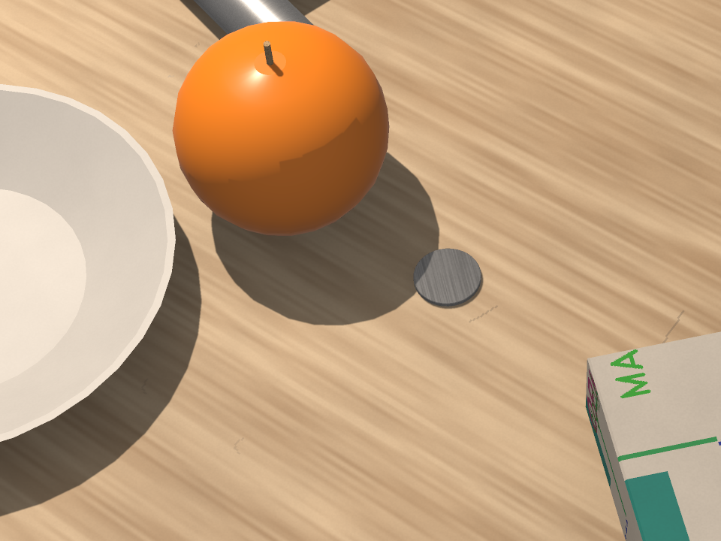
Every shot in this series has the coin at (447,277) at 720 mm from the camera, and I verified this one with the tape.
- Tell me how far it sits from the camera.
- No need to estimate: it's 720 mm.
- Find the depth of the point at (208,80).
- 697 mm from the camera.
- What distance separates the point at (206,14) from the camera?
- Depth: 807 mm.
